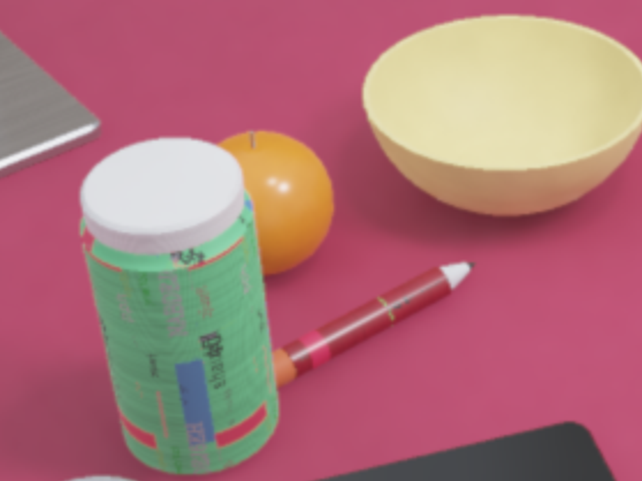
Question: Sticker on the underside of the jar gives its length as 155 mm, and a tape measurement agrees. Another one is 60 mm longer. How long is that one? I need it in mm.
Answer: 215

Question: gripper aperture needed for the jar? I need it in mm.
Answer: 72

